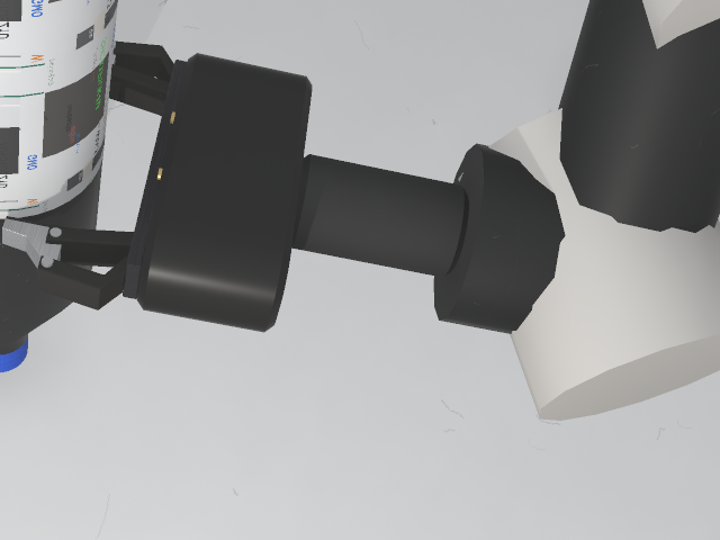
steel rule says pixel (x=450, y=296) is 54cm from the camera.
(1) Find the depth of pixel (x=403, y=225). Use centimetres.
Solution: 52.7
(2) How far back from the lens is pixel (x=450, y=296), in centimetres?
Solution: 54
